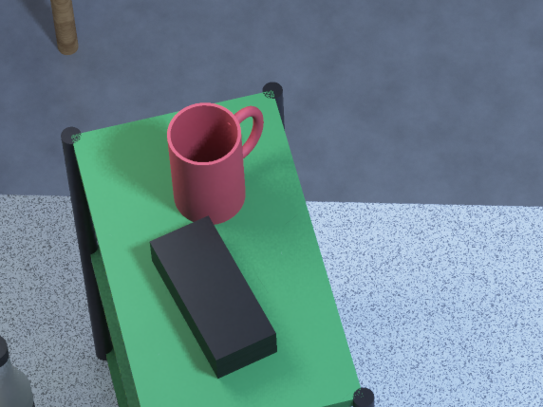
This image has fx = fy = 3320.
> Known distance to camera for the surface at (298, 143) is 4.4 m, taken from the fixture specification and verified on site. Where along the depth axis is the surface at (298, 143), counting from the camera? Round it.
That's 4.4 m.
